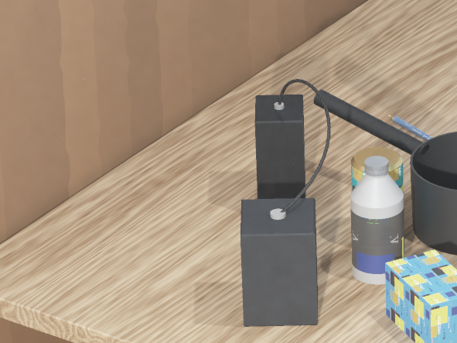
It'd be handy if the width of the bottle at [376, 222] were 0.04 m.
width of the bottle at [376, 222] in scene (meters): 0.07
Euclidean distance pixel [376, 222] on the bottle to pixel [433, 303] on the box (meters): 0.19
